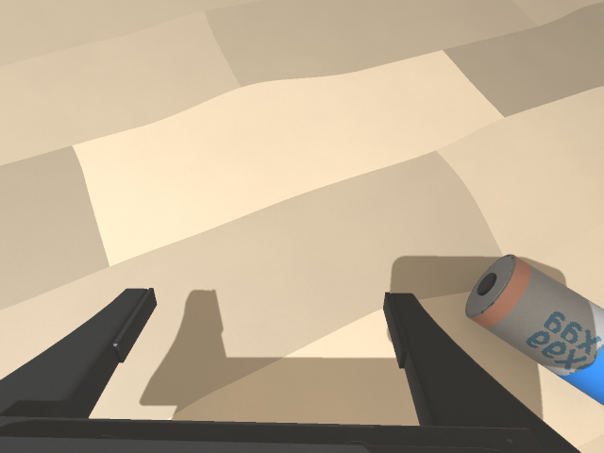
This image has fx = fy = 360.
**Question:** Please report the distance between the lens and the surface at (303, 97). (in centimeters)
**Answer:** 16.8

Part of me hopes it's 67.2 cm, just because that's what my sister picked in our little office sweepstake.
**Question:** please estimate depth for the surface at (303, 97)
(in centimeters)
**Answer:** 16.8

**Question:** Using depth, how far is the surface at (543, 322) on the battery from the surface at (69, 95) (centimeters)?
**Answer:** 19.8

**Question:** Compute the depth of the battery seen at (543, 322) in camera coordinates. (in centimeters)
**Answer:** 10.7

